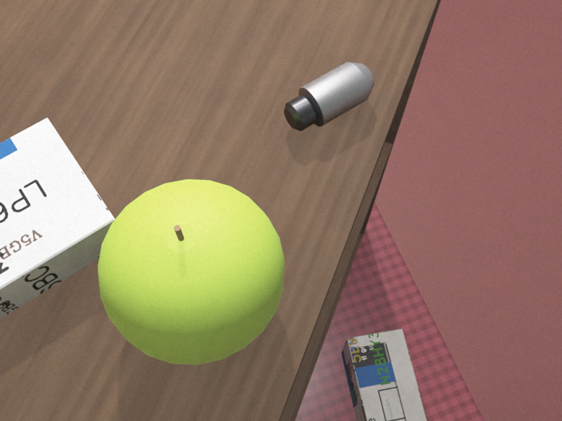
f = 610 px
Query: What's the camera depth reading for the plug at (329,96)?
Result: approximately 0.325 meters
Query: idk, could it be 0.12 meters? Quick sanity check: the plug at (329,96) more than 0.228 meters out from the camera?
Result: yep
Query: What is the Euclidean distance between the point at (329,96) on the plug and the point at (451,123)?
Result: approximately 1.462 meters
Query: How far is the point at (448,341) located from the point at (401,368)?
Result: approximately 0.81 meters
